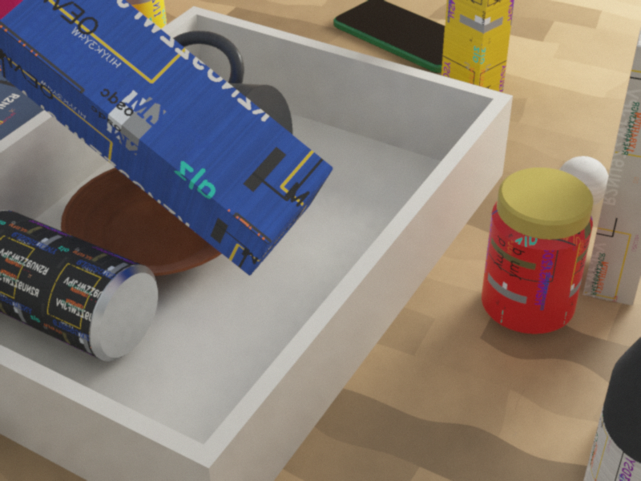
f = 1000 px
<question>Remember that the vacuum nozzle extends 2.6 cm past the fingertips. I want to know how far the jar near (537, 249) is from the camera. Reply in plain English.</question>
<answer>62.2 cm from the camera.</answer>
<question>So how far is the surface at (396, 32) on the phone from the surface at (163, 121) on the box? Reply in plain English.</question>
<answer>My estimate is 43.3 cm.</answer>
